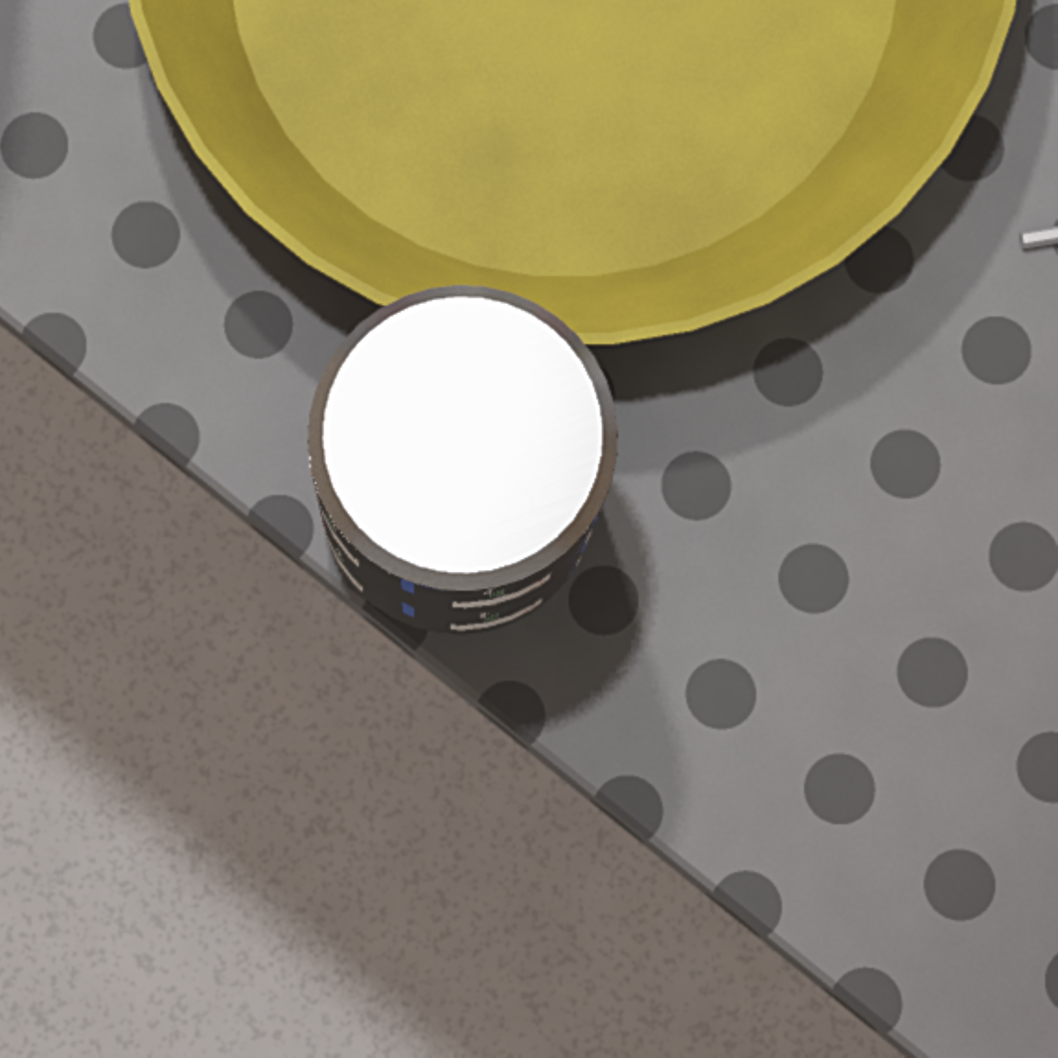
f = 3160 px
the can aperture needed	2.9 in.
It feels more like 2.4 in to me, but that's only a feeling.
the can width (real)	2.9 in.
